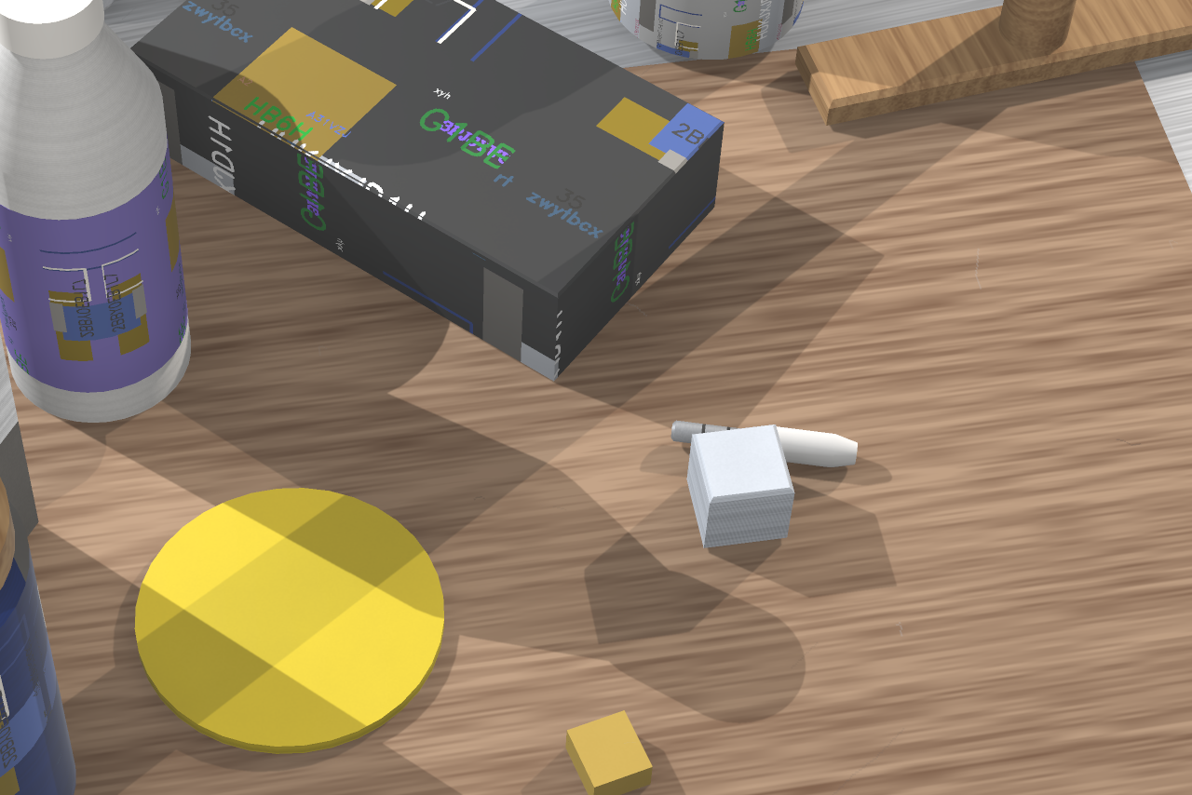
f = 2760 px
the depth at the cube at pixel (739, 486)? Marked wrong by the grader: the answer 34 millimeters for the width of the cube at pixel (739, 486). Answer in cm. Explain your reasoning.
Physical size ≈ 3.1 cm
Opposite edges: (690, 492), (790, 479)
Size in the image = √((790 − 690)² + (492 − 479)²) = 101 px
Distance from the camera = focal length × physical size ÷ size in the image = 2760 × 3.1 ÷ 101 = 84.7 cm
